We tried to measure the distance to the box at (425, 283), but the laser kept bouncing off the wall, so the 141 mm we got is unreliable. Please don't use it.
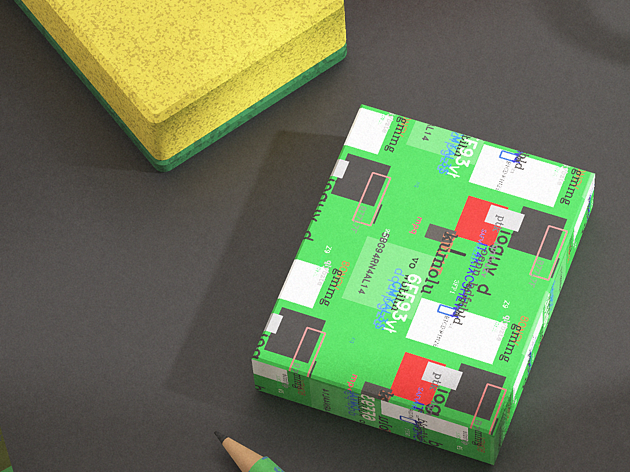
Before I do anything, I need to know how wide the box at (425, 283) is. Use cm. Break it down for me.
Depth ≈ 94.3 cm
Edges: (304, 235), (546, 327)
Size in the image = √((546 - 304)² + (327 - 235)²) = 259 px
Focal length ≈ 3190 px
True size = depth · size in the image / focal length = 94.3 · 259 / 3190 = 7.7 cm
